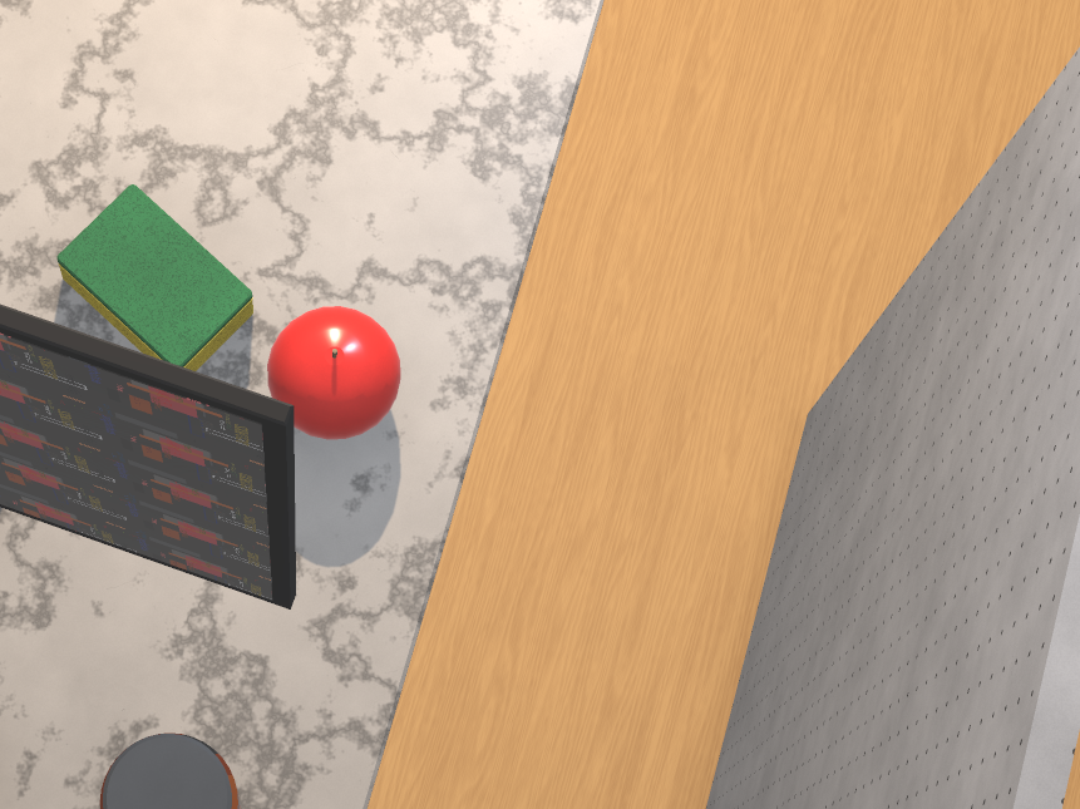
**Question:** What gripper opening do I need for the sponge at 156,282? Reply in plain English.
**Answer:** About 6 centimetres.

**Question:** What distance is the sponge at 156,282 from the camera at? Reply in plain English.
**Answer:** Estimated at 140 centimetres.

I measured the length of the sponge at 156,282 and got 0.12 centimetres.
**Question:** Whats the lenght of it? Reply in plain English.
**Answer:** That 0.12 centimetres doesn't fit this picture. I'd estimate 10 centimetres.

